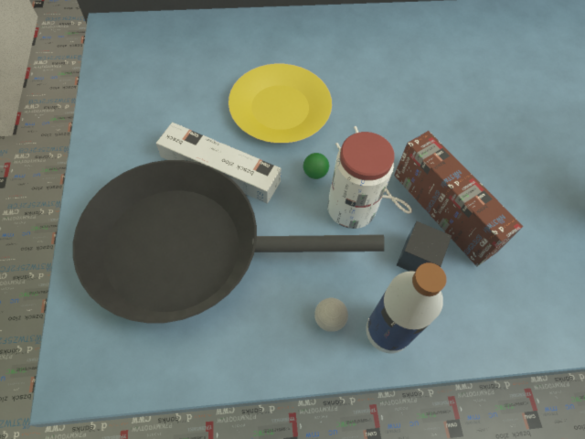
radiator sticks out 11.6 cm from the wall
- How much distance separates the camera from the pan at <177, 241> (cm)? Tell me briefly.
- The pan at <177, 241> sits about 67.6 cm away.
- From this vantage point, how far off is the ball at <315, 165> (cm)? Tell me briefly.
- Estimated at 70.7 cm.
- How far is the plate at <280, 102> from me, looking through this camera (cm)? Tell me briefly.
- I'd say 80.3 cm.
